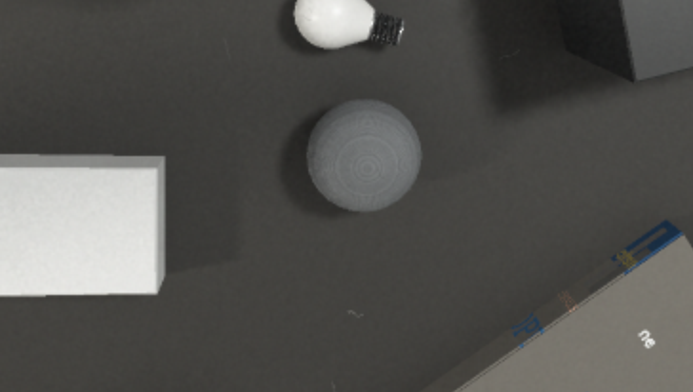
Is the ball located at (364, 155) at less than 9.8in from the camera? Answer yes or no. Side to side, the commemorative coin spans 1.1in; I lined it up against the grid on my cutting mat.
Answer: no
